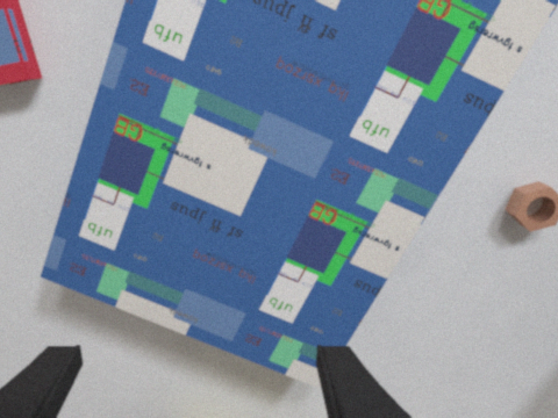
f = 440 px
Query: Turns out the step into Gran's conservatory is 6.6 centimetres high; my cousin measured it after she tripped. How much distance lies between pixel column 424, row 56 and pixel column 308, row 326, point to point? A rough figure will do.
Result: 10 centimetres
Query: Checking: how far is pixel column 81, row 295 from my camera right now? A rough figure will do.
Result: 20 centimetres
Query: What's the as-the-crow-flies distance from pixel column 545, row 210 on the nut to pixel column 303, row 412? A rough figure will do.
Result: 14 centimetres
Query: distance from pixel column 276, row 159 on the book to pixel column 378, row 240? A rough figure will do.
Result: 5 centimetres
